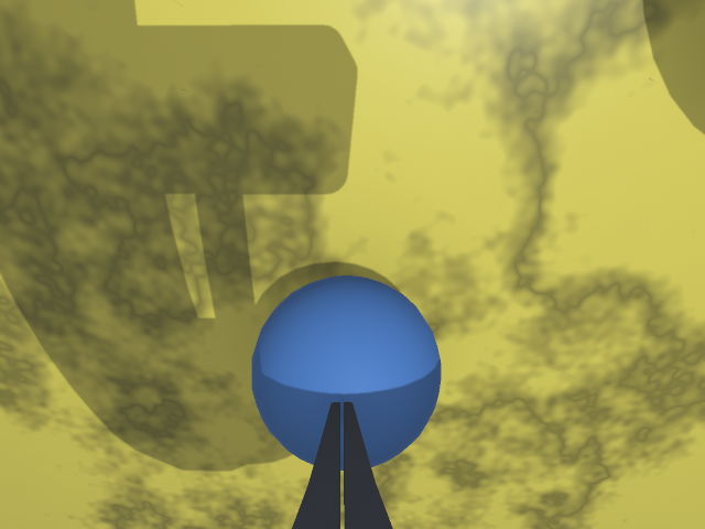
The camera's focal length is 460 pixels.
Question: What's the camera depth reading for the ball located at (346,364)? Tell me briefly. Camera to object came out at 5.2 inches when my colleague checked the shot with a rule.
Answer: You said it's 5.2 inches.

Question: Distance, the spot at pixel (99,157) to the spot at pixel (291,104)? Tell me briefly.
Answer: Straight line: 2.8 inches.

